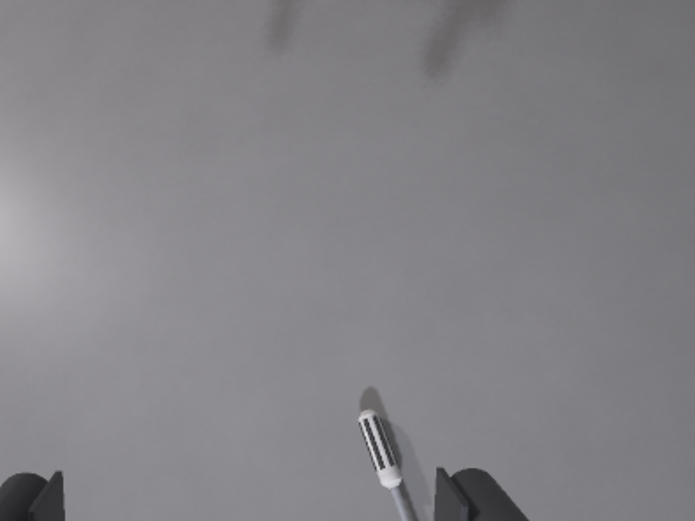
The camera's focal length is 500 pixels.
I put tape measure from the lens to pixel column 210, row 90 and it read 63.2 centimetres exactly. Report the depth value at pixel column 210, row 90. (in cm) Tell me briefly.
The answer is 63.2 centimetres.
